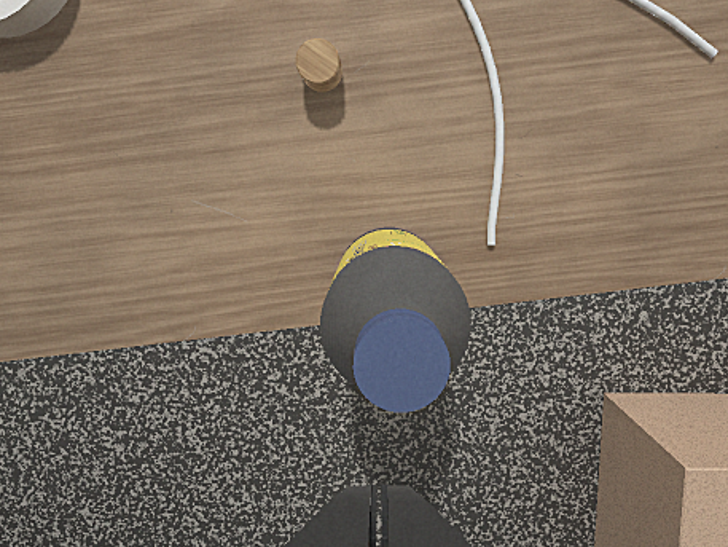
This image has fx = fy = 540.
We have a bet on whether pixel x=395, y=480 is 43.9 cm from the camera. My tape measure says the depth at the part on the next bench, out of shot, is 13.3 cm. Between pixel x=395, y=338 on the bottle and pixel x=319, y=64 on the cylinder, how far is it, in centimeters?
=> 17.4
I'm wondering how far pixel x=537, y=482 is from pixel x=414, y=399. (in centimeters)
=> 21.8
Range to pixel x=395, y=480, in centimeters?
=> 34.7
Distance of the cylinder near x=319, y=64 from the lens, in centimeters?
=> 28
